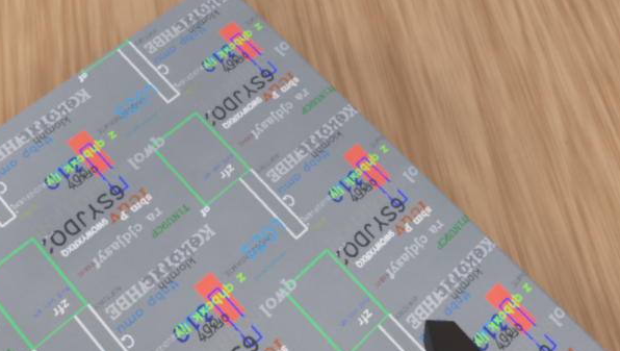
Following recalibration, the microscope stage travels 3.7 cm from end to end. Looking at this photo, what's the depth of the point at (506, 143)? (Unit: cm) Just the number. 22.9
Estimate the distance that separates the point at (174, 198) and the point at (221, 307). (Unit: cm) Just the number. 3.6
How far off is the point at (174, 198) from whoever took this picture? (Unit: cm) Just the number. 19.8
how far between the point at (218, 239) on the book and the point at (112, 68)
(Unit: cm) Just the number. 6.7
